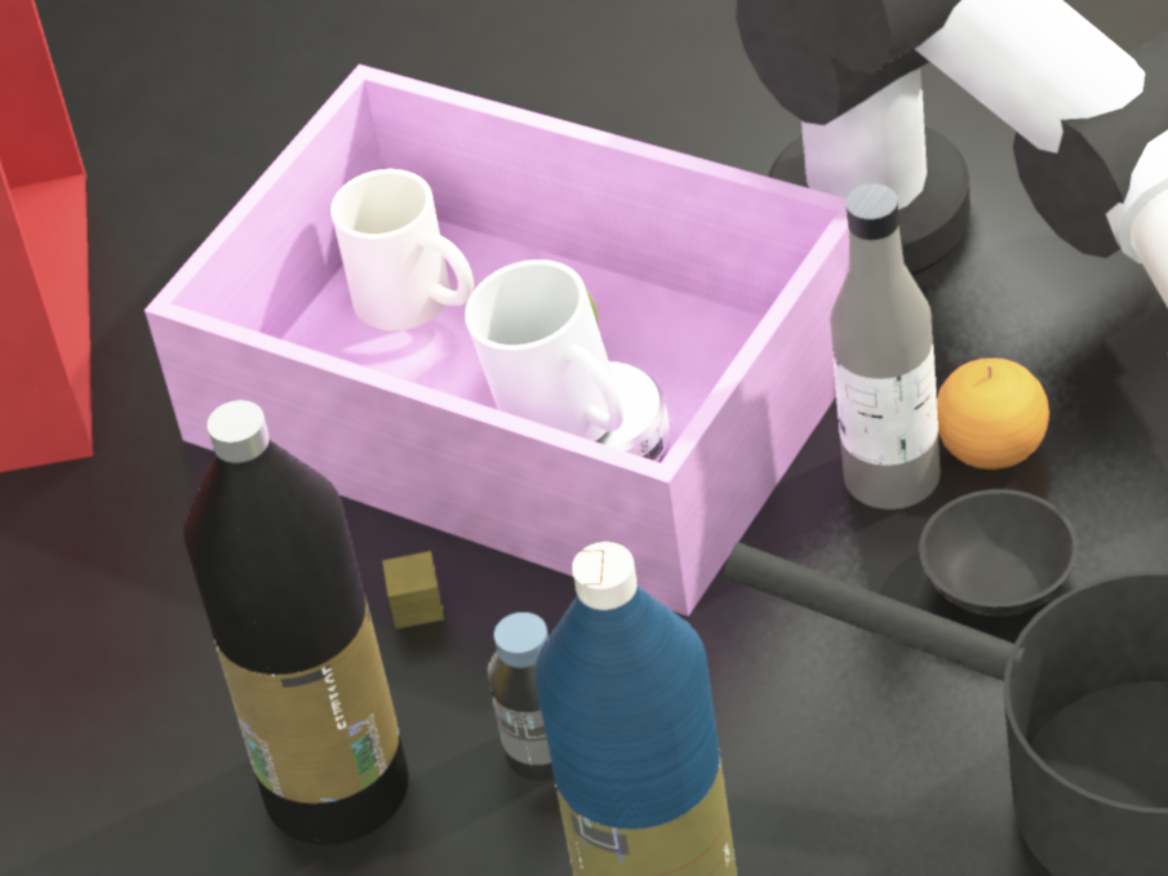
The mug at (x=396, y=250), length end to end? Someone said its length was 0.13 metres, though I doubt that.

0.11 metres

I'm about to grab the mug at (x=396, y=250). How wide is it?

0.07 metres

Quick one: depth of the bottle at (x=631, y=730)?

1.61 metres

